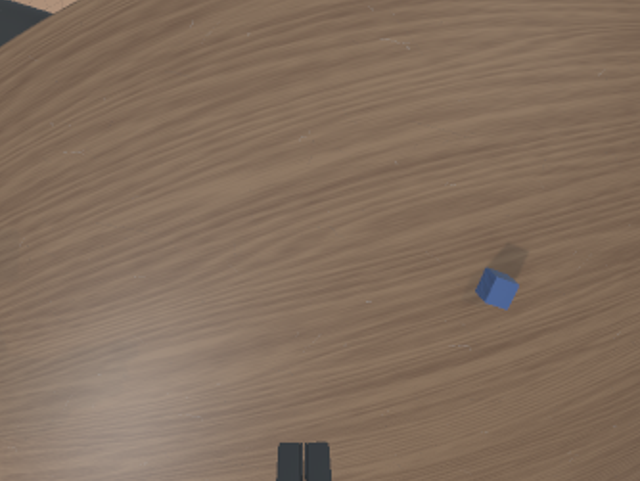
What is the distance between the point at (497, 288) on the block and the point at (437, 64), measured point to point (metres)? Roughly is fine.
0.18 metres
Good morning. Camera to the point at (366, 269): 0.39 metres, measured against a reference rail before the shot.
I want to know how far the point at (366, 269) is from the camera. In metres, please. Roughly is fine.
0.39 metres
